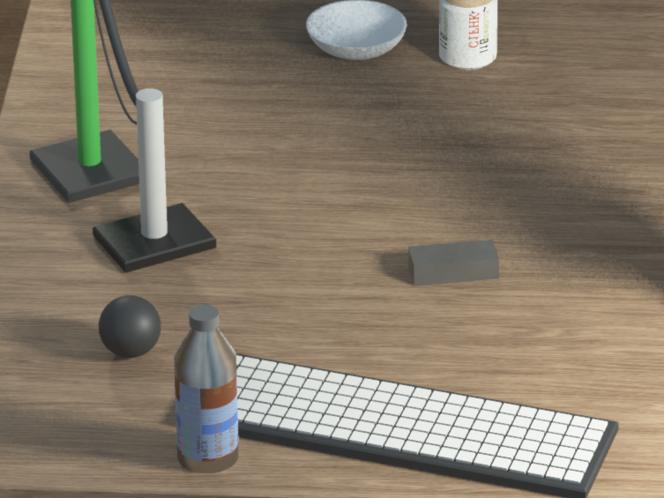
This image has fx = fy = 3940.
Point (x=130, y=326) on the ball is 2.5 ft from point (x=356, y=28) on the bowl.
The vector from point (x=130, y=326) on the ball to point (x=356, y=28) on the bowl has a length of 2.5 ft.
